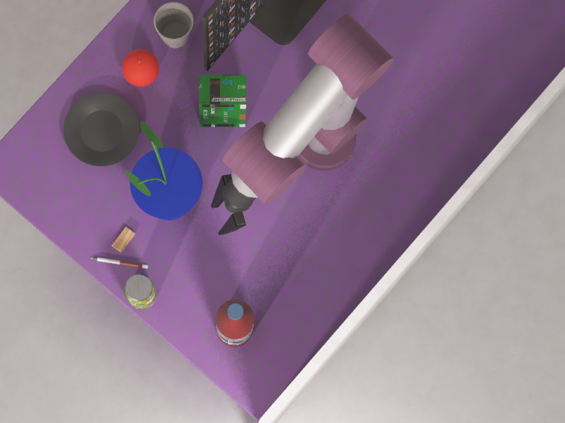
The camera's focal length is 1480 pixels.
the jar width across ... 0.06 metres
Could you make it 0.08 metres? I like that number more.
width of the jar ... 0.06 metres
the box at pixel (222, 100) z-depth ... 3.01 metres
